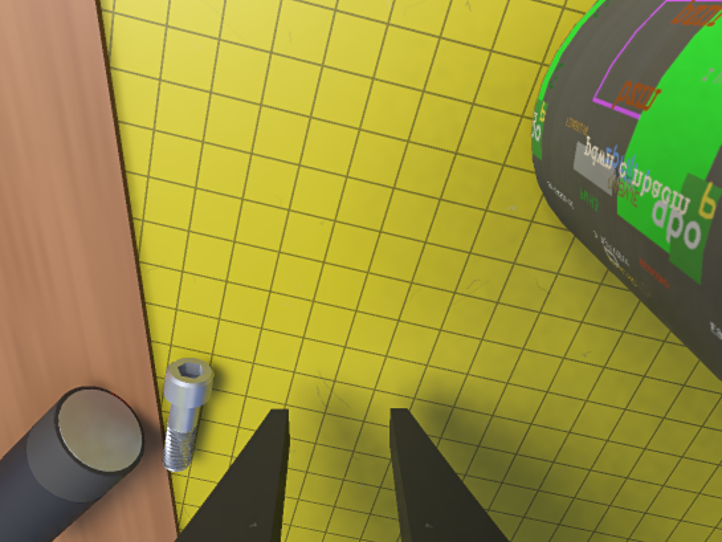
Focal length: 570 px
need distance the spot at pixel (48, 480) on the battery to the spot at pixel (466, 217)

0.118m

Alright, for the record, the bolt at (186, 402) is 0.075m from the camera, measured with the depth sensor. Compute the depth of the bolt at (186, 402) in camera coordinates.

0.075m

